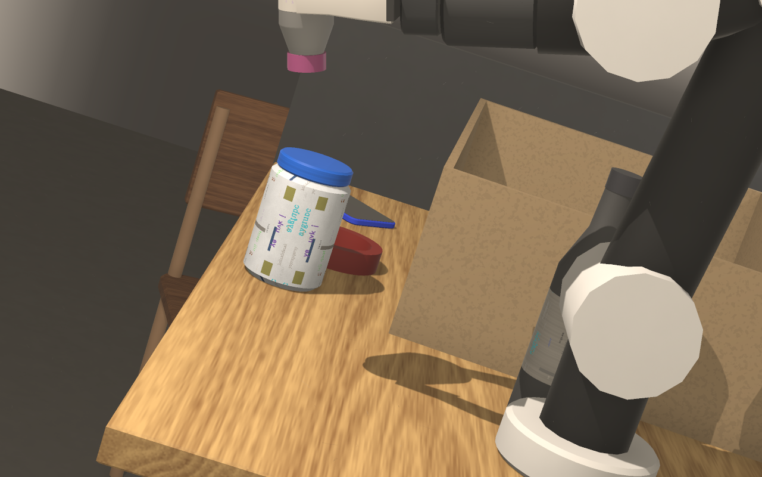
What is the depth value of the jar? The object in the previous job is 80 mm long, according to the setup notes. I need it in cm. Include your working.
Real span ≈ 13.8 cm
Edge pixels: (278, 287), (319, 153)
Span in pixels = √((319 - 278)² + (287 - 153)²) = 140 px
Focal length ≈ 1410 px
Depth = focal length × real span / span in pixels = 1410 × 13.8 / 140 = 139.0 cm
